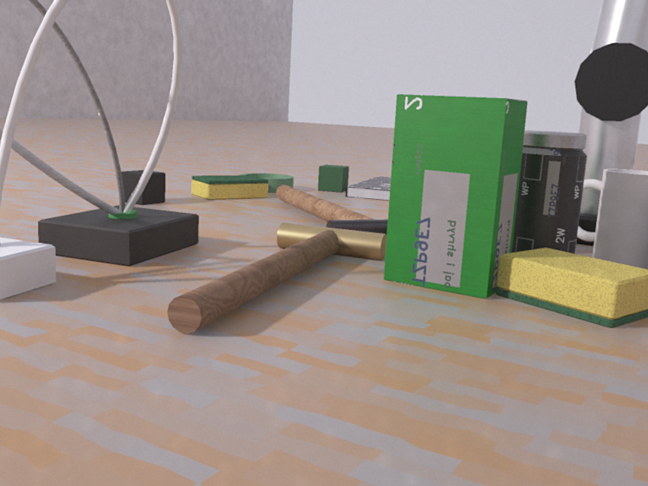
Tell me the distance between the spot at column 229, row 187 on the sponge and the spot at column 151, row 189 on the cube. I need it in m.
0.133
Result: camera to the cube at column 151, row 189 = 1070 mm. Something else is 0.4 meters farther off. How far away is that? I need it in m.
1.47
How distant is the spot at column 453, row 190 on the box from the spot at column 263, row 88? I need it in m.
6.012
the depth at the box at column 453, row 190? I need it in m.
0.625
